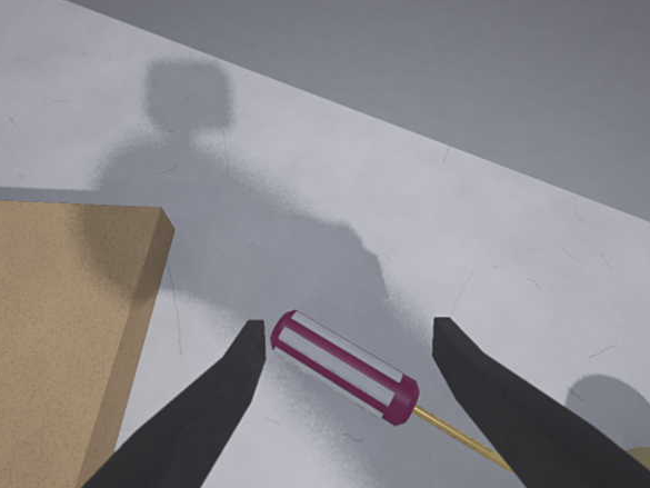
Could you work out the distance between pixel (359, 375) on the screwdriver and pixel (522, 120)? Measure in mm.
1366

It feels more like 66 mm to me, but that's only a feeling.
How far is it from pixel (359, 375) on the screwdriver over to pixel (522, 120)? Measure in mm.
1366

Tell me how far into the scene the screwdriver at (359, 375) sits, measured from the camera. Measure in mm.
157

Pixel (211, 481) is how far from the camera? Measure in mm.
156

